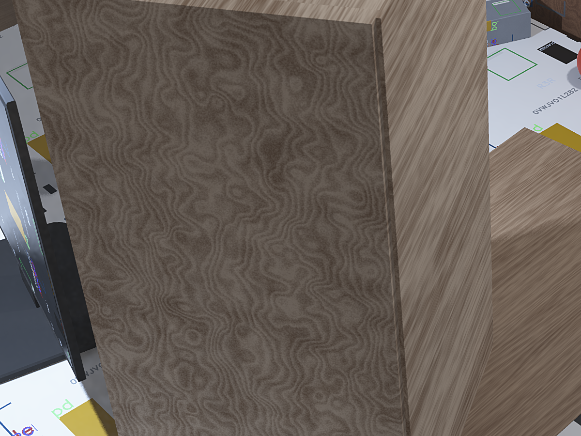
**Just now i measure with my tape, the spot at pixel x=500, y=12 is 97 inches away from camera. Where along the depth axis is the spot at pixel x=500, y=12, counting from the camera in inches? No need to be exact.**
97 inches

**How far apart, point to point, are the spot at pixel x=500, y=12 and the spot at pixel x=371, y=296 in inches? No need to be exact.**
45 inches

